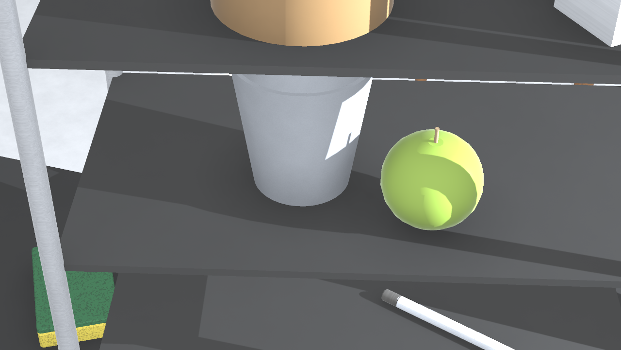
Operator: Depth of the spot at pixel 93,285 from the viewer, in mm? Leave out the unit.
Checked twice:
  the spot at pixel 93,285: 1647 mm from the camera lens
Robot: 1647
